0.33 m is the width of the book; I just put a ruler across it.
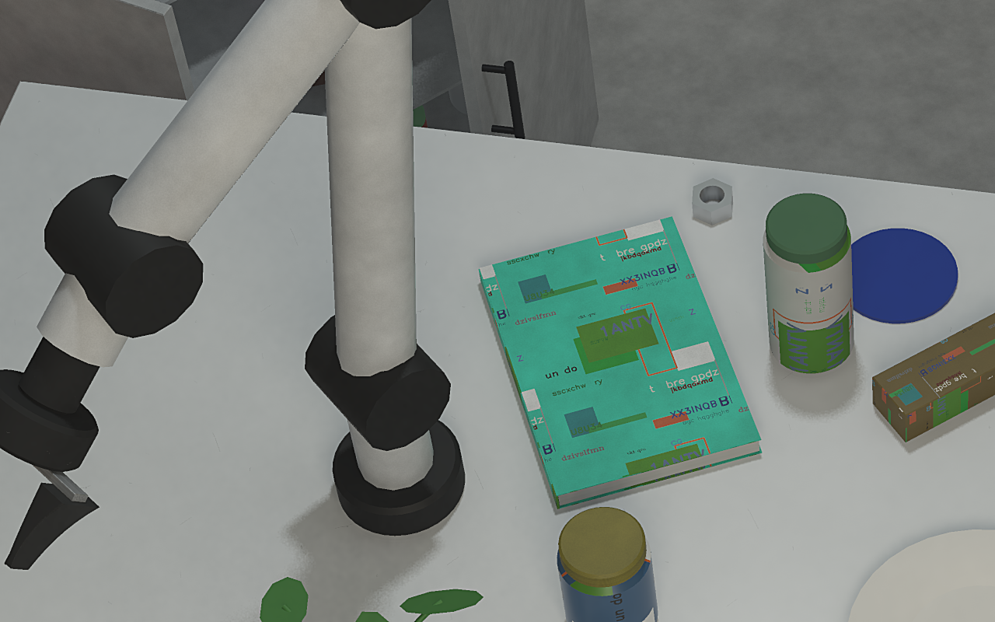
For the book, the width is 0.33 m.
